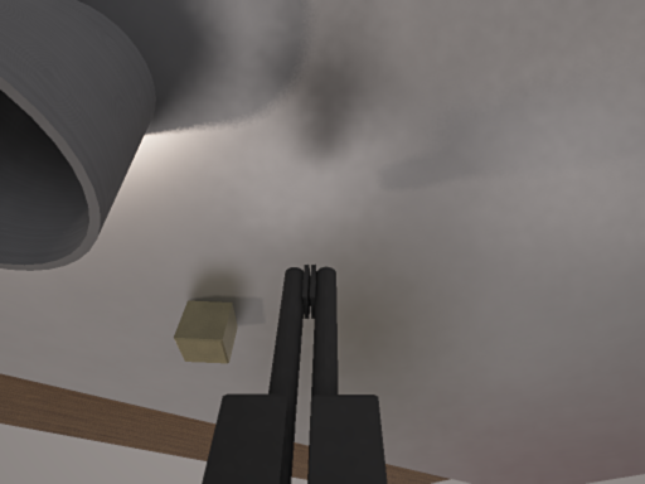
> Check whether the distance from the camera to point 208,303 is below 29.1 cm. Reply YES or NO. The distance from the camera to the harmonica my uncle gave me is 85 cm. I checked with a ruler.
YES
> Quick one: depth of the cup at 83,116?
about 9 cm
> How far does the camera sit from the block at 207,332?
about 23.1 cm
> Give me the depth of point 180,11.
about 12.6 cm
